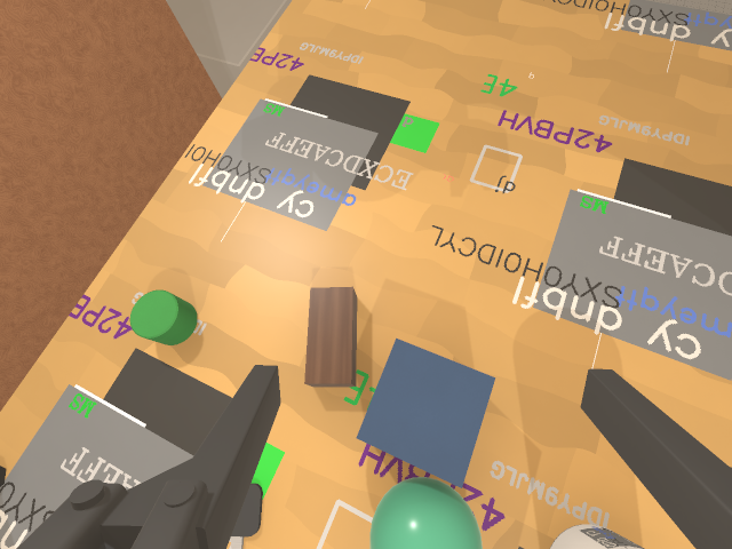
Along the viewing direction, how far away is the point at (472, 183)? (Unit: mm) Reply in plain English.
Estimated at 300 millimetres.

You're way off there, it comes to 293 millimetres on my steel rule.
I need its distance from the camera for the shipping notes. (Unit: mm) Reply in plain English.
Depth: 293 millimetres.

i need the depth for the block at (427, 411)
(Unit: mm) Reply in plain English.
188 millimetres from the camera.

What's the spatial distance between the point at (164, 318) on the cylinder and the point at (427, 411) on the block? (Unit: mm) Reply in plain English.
I get 178 millimetres.

